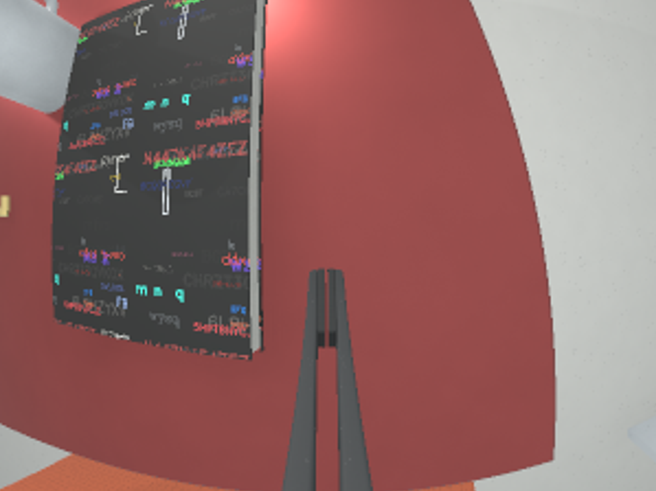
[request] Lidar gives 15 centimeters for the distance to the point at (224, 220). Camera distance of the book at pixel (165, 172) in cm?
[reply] approx. 15.6 centimetres
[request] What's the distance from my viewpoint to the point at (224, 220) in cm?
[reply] 15 centimetres
